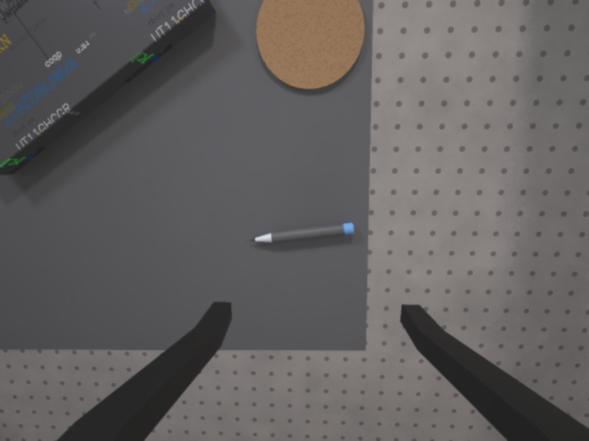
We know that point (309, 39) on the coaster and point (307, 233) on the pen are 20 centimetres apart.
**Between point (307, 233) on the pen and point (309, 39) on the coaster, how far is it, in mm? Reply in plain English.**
The straight-line distance between point (309, 39) on the coaster and point (307, 233) on the pen is 200 mm.

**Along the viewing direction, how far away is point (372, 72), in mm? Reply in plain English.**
Point (372, 72) is at a depth of 322 mm.

